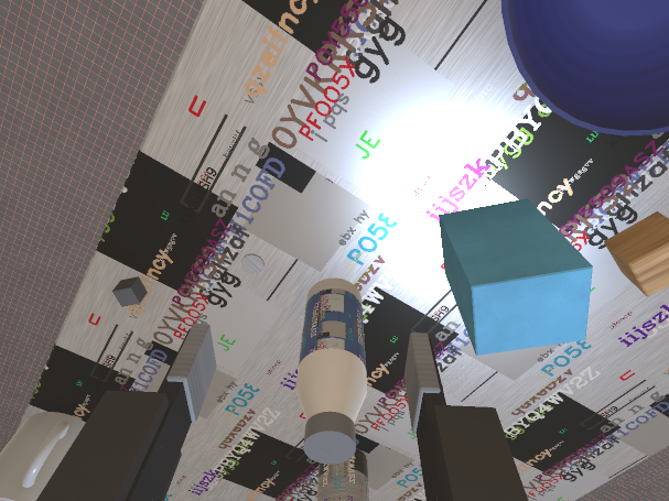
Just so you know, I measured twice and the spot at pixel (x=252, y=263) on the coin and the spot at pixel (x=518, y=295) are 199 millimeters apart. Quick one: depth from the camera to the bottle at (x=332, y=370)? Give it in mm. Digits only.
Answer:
264
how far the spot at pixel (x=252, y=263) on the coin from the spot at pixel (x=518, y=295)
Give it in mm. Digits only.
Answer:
199
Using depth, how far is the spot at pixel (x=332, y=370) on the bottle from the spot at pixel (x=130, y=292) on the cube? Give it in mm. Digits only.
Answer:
185
